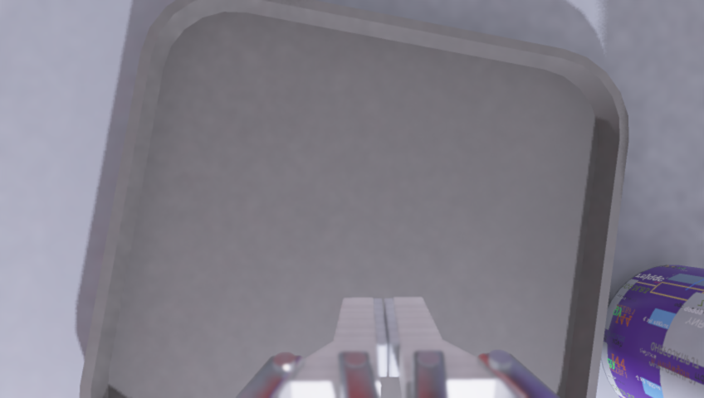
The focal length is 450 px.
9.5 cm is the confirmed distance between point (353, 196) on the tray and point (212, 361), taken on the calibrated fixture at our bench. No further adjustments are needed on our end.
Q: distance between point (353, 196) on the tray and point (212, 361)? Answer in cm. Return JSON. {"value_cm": 9.5}
